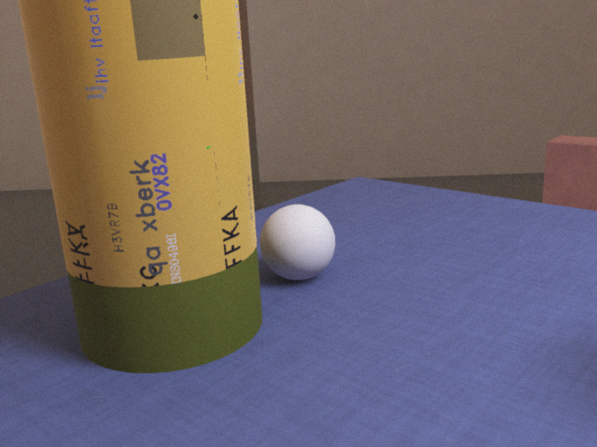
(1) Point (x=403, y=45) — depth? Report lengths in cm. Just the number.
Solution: 334.3
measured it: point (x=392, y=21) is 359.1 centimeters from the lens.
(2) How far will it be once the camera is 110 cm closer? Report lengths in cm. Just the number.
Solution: 249.1
